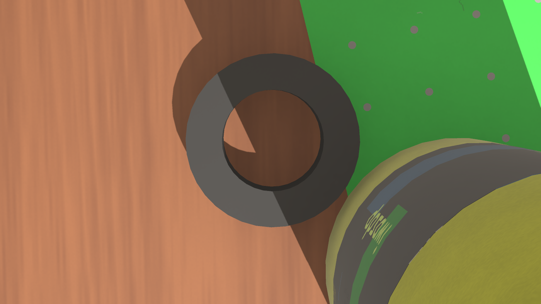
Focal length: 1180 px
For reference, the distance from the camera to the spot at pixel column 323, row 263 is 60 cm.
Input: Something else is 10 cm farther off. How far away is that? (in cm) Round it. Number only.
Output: 70
